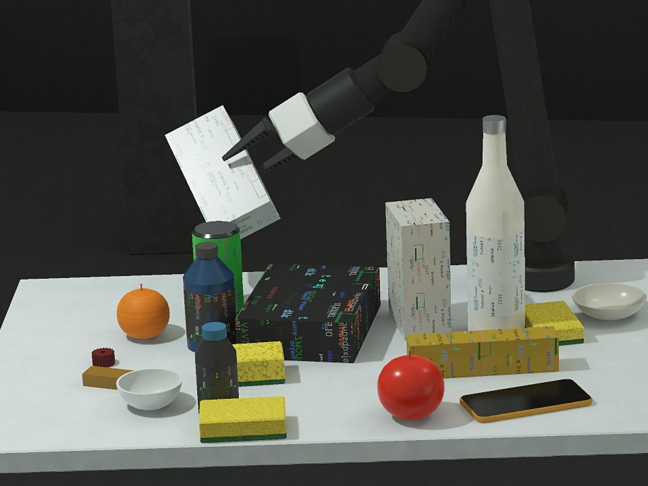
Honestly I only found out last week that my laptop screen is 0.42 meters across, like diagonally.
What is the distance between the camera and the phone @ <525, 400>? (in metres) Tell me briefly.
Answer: The camera depth at the phone @ <525, 400> is 2.64 meters.
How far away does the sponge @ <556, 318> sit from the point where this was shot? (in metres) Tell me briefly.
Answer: The sponge @ <556, 318> sits 2.85 meters from the camera.
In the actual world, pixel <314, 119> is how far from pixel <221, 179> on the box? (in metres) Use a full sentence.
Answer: The distance from pixel <221, 179> on the box to pixel <314, 119> is 0.16 meters.
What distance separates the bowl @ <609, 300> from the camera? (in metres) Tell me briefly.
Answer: The depth of the bowl @ <609, 300> is 2.95 meters.
